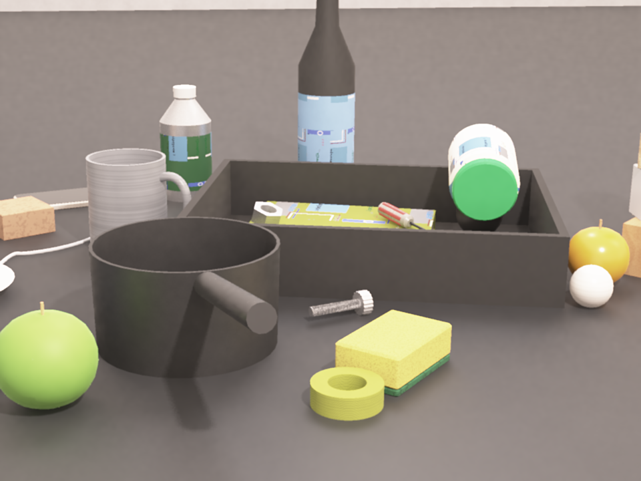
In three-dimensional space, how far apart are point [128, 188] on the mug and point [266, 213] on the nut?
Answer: about 15.9 centimetres
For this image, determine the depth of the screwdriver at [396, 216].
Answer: about 124.8 centimetres
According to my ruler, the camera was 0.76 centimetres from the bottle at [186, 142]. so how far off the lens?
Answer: It looks closer to 143.1 centimetres, so I'd double-check that 0.76 centimetres.
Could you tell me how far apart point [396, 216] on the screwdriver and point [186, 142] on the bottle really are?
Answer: about 34.1 centimetres
